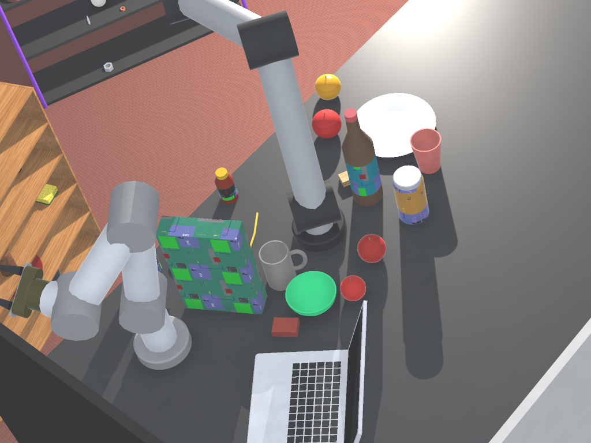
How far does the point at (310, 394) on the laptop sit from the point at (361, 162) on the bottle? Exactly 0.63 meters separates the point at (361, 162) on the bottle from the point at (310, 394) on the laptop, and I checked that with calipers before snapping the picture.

0.63 meters

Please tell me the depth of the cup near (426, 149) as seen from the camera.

3.79 meters

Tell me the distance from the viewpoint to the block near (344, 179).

3.8 meters

